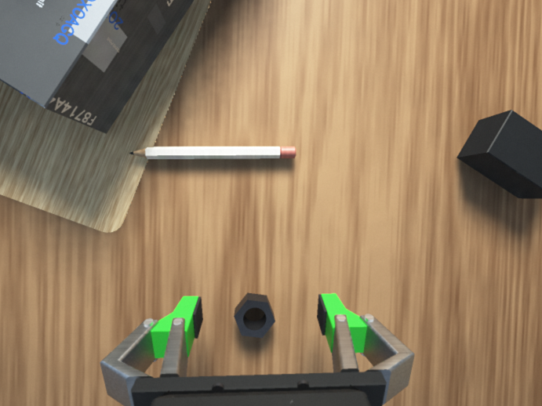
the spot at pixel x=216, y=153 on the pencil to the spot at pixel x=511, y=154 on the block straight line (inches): 8
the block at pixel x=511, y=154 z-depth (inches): 7
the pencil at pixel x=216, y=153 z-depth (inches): 7
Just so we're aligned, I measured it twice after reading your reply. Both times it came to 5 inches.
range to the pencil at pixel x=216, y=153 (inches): 5
